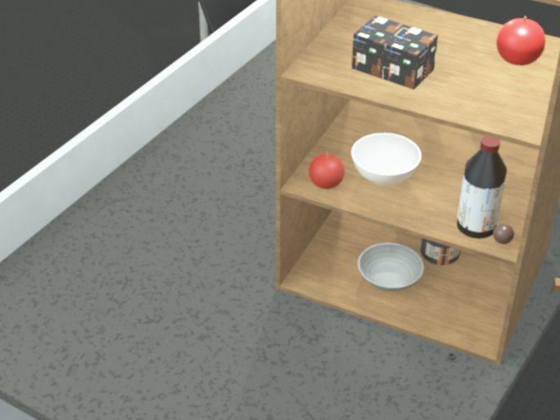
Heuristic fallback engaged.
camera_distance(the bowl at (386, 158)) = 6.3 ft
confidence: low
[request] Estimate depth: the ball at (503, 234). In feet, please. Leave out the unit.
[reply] 5.4
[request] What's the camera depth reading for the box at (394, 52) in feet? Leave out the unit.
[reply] 5.2
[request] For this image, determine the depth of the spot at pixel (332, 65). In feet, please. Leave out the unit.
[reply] 5.4
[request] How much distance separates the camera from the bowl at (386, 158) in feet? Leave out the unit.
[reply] 6
